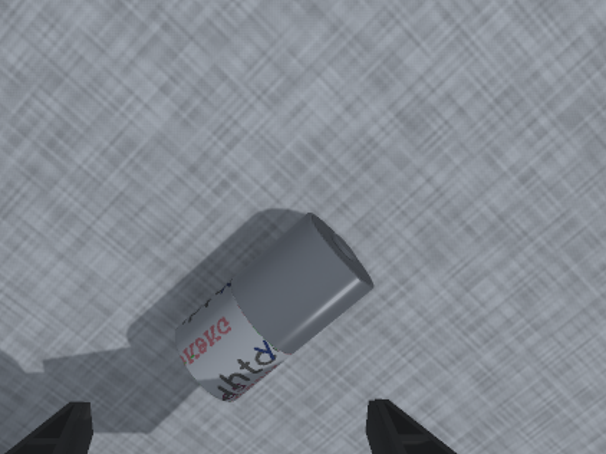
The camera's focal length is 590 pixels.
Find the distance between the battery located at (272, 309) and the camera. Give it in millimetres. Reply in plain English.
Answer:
Its depth is about 149 mm.
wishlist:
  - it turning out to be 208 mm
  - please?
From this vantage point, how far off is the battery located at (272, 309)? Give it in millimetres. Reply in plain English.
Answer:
I'd estimate 149 mm.
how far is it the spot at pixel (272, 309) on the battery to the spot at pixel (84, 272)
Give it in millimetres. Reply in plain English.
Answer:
Somewhere around 58 mm.
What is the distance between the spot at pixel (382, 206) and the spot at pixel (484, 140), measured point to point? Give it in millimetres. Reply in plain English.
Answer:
Looks like 32 mm.
